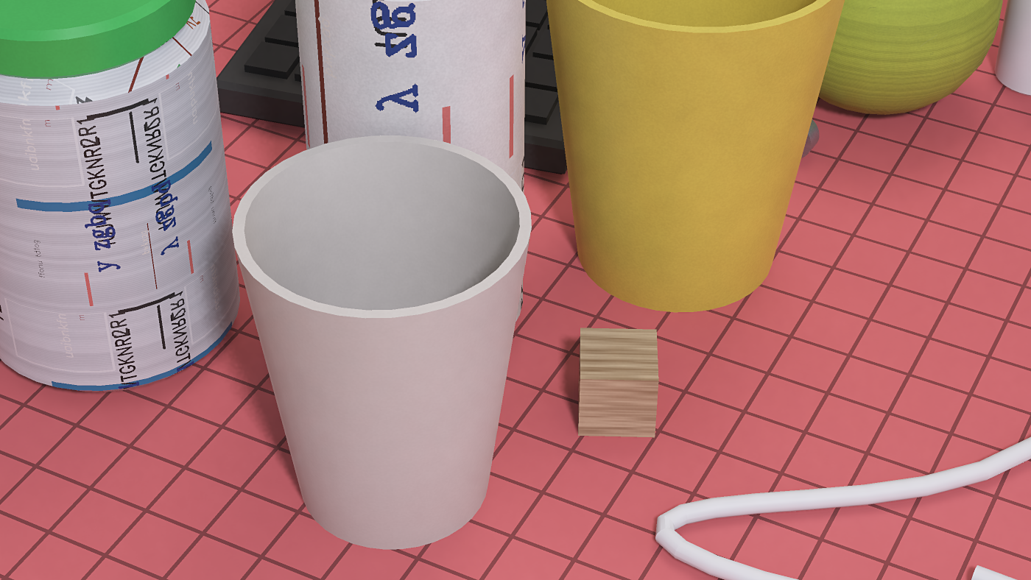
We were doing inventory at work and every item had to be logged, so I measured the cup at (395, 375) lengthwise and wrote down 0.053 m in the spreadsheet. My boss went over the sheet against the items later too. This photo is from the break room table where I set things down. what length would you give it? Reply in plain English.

0.053 m.

